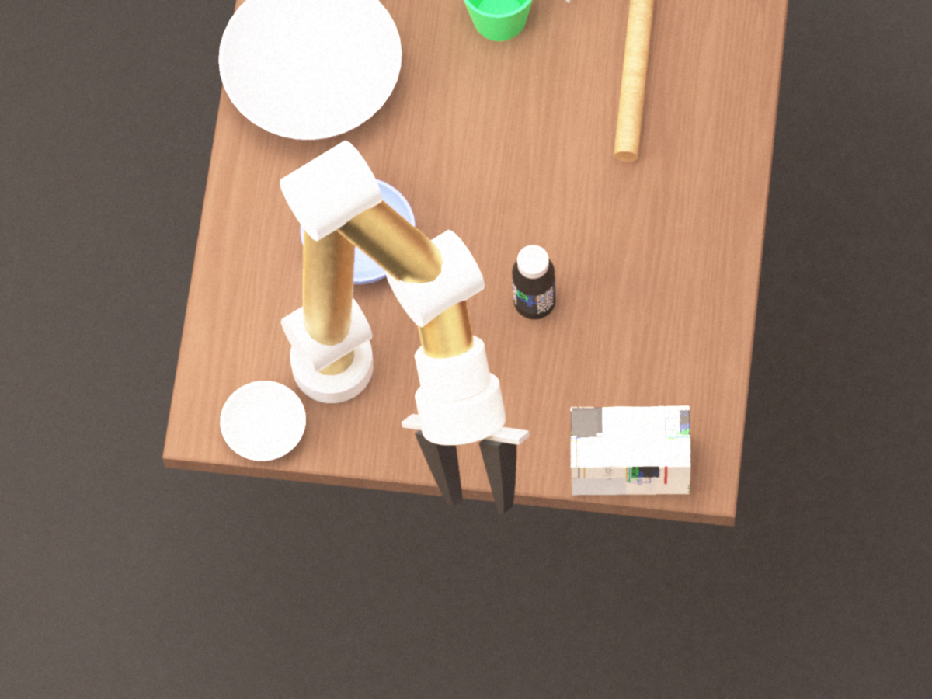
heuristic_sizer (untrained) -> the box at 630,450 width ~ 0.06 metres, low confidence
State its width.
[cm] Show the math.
Depth ~ 396.4 cm
Edges: (572, 451), (690, 450)
Apparent size = sqrt((690 - 572)**2 + (451 - 450)**2) = 118 px
Focal length ~ 4070 px
Real size = depth * apparent size / focal length = 396.4 * 118 / 4070 = 11.5 cm
